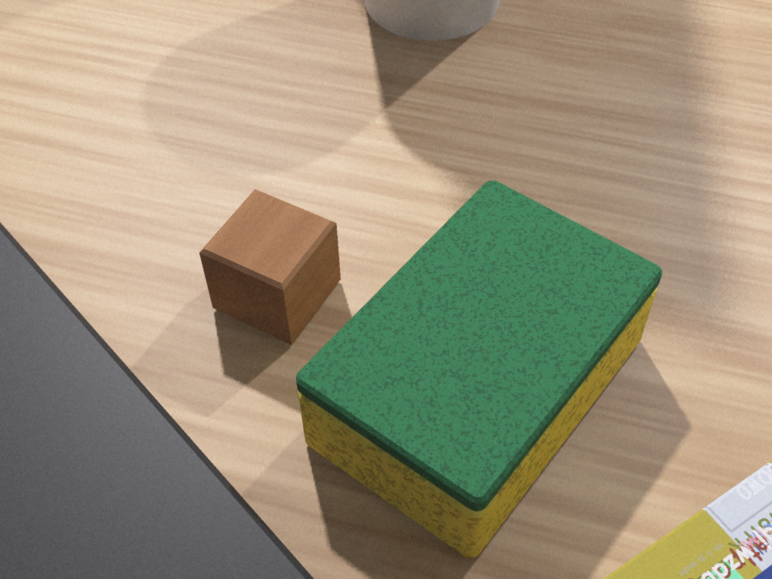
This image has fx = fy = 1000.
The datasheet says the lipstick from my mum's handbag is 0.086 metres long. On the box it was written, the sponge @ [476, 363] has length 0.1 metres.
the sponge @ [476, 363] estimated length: 0.1 metres
